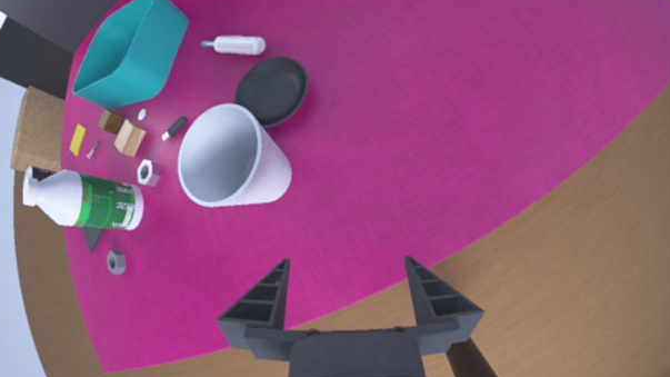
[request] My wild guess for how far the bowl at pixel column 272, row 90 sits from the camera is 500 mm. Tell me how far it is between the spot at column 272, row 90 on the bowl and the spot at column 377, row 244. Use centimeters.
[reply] 20.2
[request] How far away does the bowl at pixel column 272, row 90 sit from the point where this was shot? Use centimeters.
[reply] 29
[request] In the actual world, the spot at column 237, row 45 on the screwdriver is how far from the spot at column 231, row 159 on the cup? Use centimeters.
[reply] 15.6
